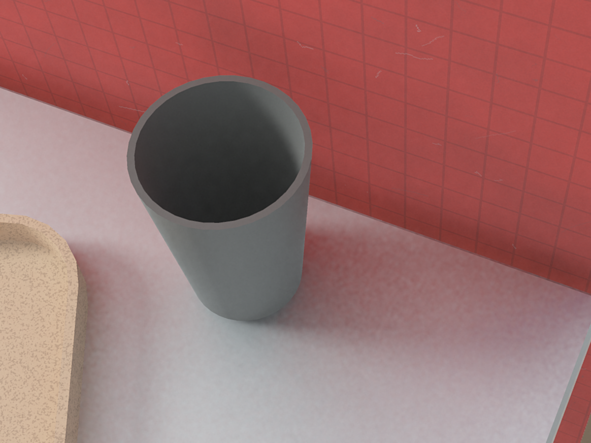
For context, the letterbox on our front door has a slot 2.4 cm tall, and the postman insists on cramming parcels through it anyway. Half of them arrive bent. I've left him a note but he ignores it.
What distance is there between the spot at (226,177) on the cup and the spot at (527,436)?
Around 17 cm
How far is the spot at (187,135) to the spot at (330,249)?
Around 9.3 cm
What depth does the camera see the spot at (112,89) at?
Around 60.8 cm
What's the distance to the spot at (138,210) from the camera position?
Around 57.7 cm
